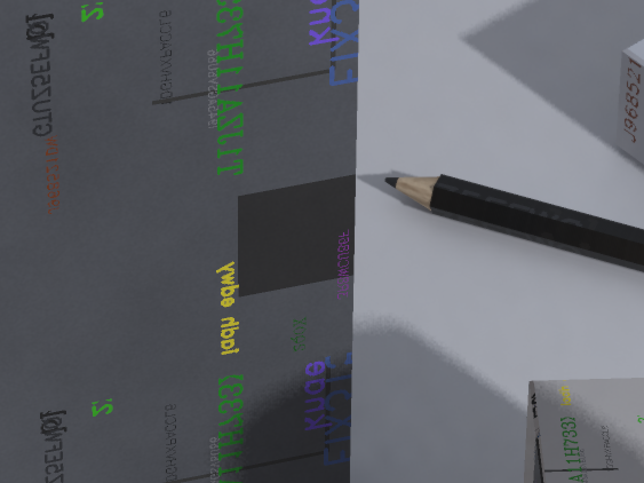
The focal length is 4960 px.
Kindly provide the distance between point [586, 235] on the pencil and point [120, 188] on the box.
About 0.183 metres

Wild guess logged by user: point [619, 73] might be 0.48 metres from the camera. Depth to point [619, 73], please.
About 1.123 metres

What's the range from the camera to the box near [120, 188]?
About 0.914 metres

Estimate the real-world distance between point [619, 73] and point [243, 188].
About 0.219 metres

